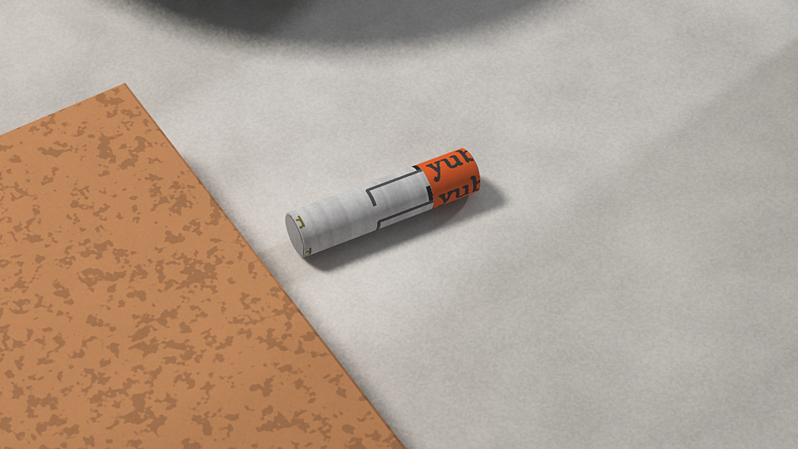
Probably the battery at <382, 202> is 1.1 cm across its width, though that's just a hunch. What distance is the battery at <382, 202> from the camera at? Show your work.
True span: about 1.0 cm
Endpoints: (375, 179), (391, 223)
Span in the image = sqrt((391 - 375)^2 + (223 - 179)^2) = 47 px
Focal length: about 1820 px
Distance = focal length * true span / span in the image = 1820 * 1.0 / 47 = 38.7 cm
